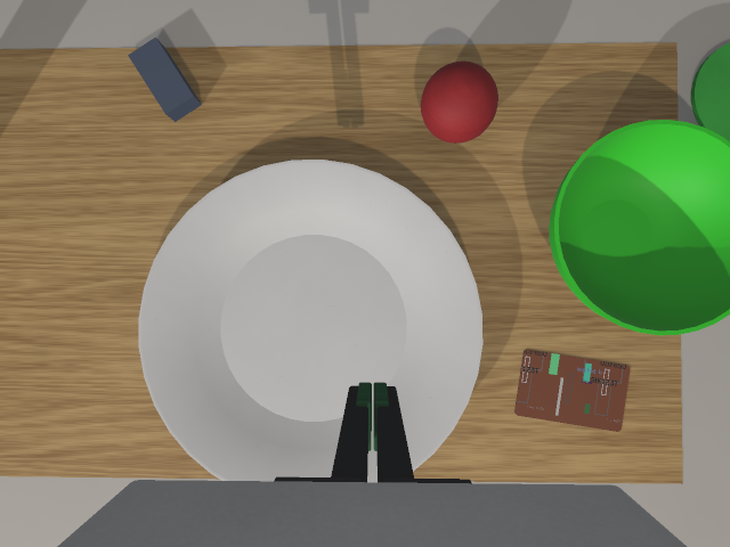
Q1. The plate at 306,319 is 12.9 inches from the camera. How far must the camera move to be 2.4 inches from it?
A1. 10.5 inches

